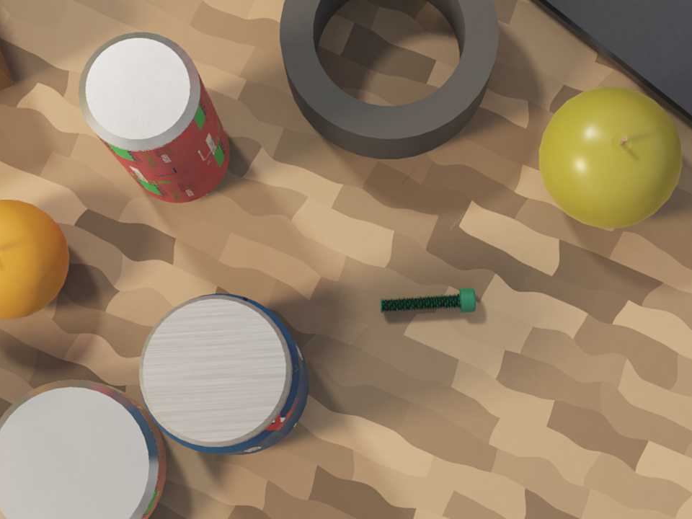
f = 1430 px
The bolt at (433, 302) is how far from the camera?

730 millimetres from the camera.

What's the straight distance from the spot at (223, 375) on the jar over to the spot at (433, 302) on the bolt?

Approximately 150 millimetres.

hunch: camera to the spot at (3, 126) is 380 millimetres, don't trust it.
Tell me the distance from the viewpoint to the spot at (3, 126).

757 millimetres, roughly.

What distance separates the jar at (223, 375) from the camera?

620 millimetres, roughly.

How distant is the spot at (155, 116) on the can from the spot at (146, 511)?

approx 202 millimetres

